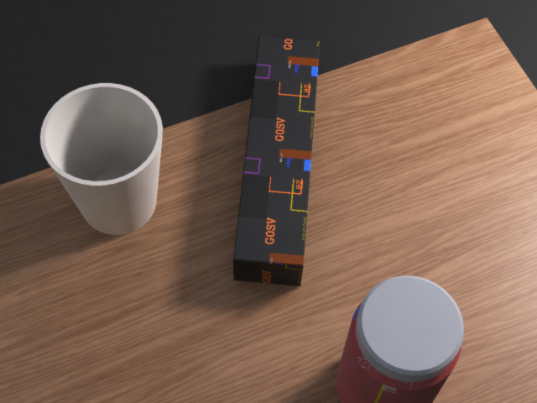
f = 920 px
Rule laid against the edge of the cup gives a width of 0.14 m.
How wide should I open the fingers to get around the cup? 0.14 m.
